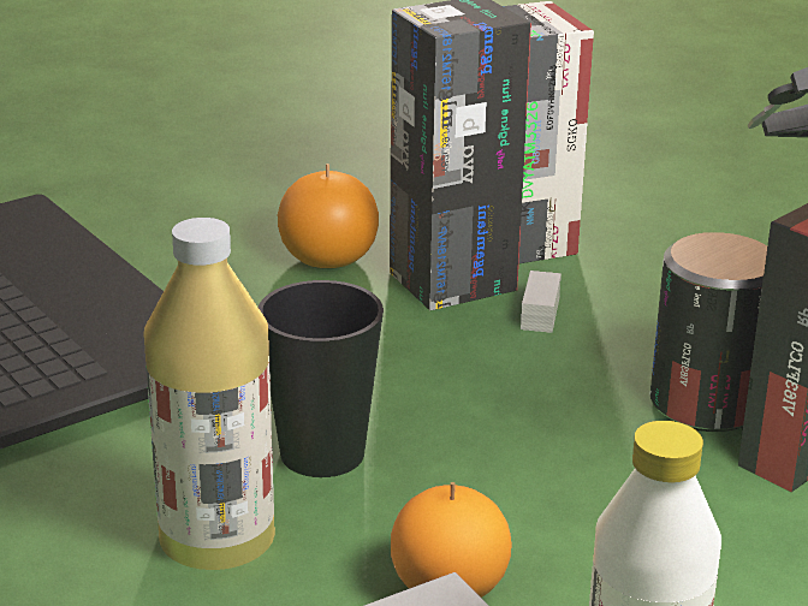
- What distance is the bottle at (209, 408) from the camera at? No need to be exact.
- 85 cm
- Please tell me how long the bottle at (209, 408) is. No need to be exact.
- 20 cm
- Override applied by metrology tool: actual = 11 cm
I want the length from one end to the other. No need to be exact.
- 11 cm
